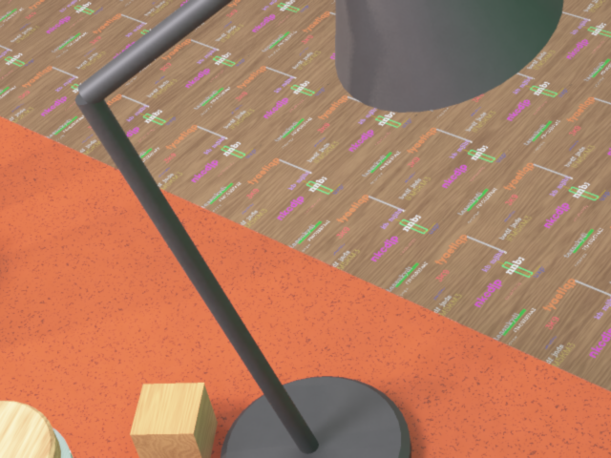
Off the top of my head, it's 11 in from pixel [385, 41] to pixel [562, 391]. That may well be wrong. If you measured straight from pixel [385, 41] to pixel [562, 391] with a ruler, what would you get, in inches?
13 in

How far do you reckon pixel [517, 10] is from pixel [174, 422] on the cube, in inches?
14 in

